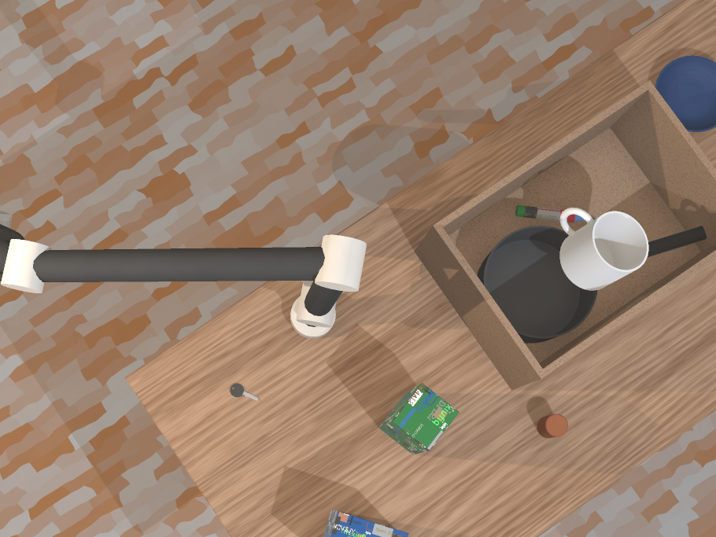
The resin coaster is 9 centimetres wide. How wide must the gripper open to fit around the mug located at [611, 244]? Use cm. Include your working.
Distance ~ 208.6 cm
Opposite edges: (560, 248), (648, 250)
Size in pixels = sqrt((648 - 560)**2 + (250 - 248)**2) = 88 px
Focal length ~ 1450 px
Real size = distance * size in pixels / focal length = 208.6 * 88 / 1450 = 12.7 cm
